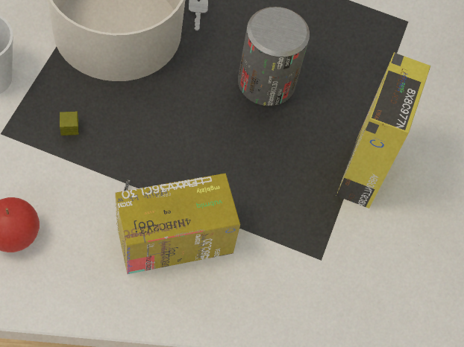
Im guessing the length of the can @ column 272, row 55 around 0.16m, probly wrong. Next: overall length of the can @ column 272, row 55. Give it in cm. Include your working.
Depth ≈ 103.5 cm
Edge pixels: (260, 104), (284, 8)
Size in pixels = √((284 - 260)² + (104 - 8)²) = 99 px
Focal length ≈ 860 px
True size = depth · size in pixels / focal length = 103.5 · 99 / 860 = 11.9 cm
